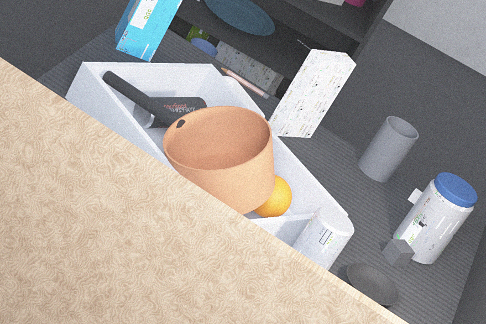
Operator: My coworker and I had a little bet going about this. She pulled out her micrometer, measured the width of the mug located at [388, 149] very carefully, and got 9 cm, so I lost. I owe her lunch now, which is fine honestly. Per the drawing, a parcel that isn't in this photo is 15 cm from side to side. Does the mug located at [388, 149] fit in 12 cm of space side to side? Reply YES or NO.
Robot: YES
